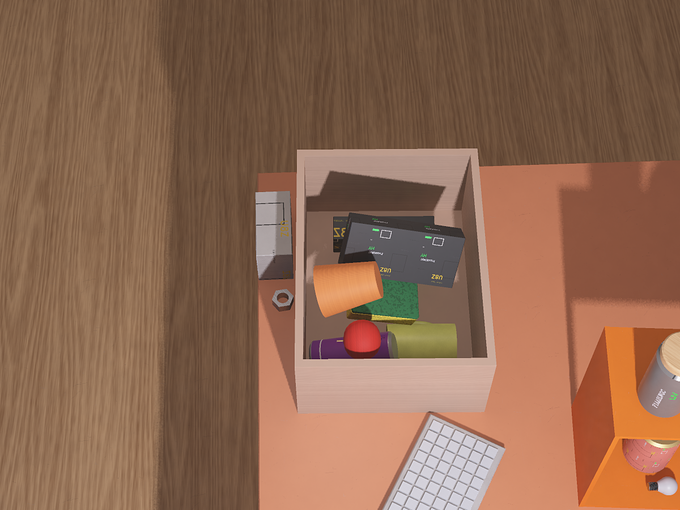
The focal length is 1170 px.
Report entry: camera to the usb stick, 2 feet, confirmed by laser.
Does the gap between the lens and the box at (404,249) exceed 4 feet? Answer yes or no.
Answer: yes
